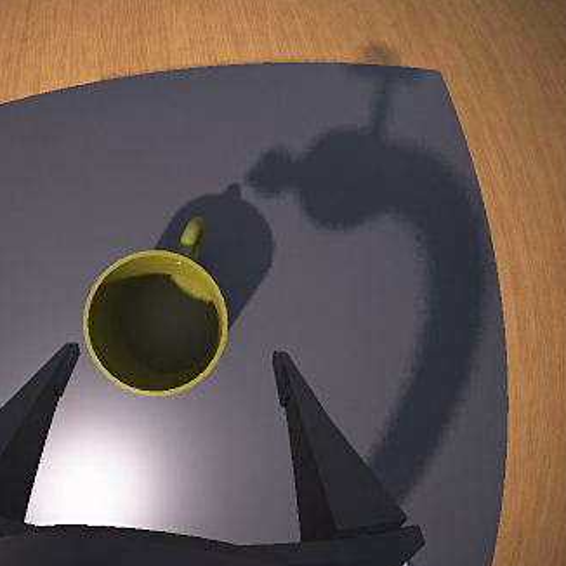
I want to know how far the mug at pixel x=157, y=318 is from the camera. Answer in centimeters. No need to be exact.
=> Roughly 31cm
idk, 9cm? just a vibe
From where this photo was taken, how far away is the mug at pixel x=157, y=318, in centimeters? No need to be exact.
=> Roughly 31cm
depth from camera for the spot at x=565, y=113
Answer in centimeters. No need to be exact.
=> Roughly 146cm
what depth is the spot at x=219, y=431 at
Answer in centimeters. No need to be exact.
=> Roughly 31cm
